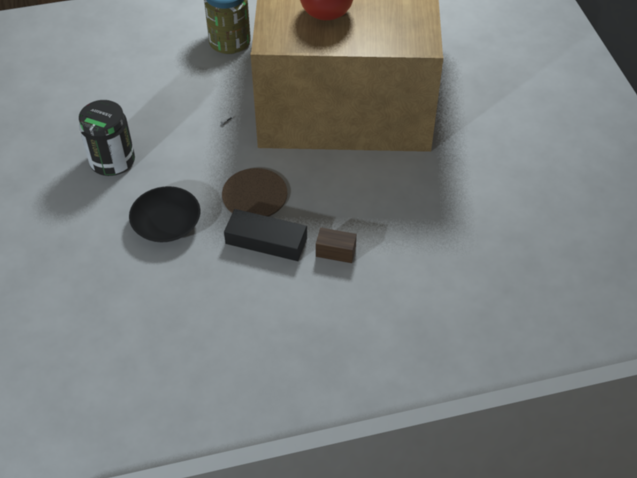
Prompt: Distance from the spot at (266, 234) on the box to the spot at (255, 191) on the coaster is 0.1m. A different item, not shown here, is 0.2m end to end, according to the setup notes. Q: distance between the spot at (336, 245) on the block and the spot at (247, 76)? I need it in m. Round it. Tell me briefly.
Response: Straight line: 0.4m.

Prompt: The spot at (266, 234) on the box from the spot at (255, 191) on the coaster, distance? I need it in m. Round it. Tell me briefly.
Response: You said it's 0.1m.

